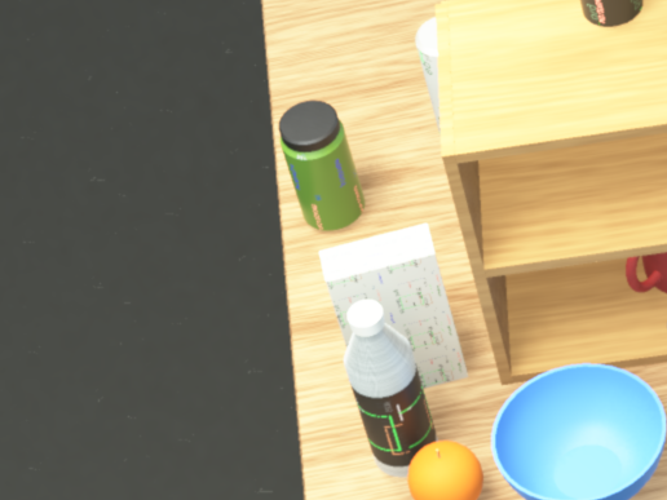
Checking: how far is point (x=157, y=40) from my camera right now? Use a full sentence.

The camera is separated from point (x=157, y=40) by 4.6 m.

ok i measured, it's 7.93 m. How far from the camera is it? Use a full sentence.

The z-distance from the camera to point (x=157, y=40) is 7.93 m.

